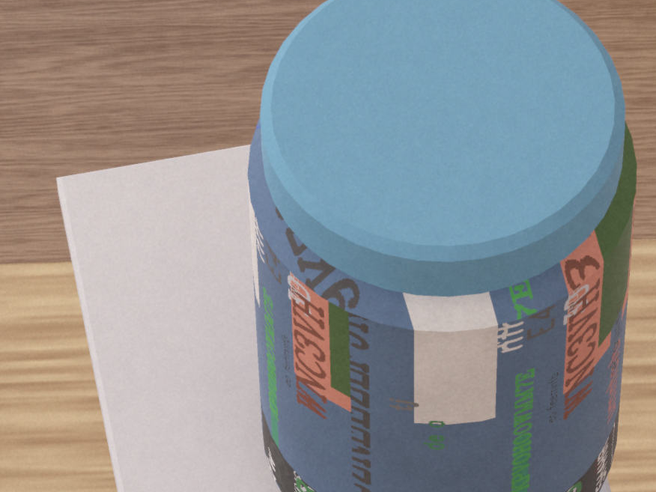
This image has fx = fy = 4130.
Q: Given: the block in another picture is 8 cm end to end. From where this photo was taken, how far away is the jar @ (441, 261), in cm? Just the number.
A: 72.5
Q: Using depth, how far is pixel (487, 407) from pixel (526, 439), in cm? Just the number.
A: 1.8
